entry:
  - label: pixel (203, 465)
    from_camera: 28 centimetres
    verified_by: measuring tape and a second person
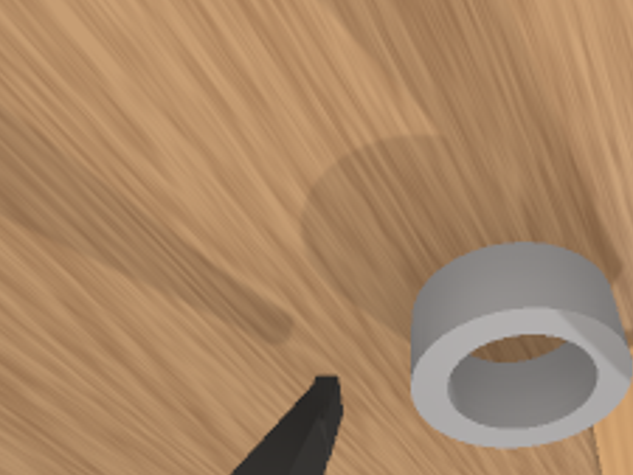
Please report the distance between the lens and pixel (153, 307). 22.5 centimetres
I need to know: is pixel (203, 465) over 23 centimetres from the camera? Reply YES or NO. YES
